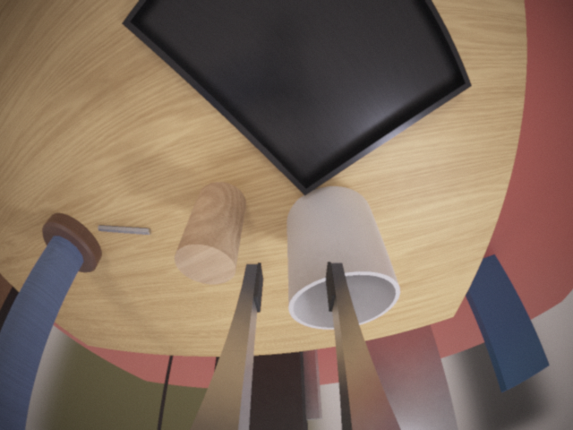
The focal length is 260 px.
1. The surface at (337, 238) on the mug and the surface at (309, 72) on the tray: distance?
~110 millimeters
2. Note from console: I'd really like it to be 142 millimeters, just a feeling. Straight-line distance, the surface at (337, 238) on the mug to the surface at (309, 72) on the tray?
I get 110 millimeters.
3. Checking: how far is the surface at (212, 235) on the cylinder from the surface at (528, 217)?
My estimate is 2092 millimeters.
